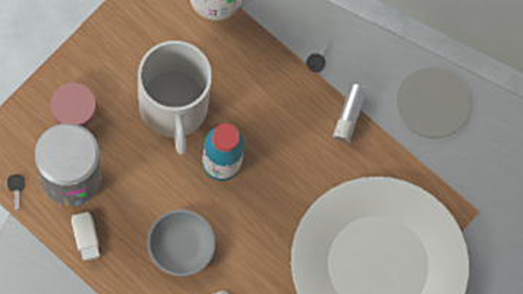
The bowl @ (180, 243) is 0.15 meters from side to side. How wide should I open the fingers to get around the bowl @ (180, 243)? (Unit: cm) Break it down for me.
True span = 15.0 cm (from the question)
There's nothing to calculate: the width is 15.0 cm.
